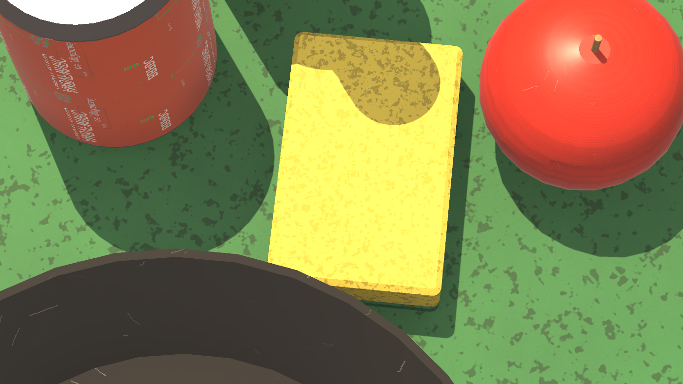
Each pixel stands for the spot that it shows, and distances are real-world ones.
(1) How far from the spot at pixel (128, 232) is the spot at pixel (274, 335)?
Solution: 2.9 inches
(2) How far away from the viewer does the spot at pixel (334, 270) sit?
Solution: 26.8 inches
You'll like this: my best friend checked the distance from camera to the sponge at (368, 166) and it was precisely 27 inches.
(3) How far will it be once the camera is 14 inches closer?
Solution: 13 inches
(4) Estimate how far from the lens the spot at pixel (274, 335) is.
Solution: 26.5 inches
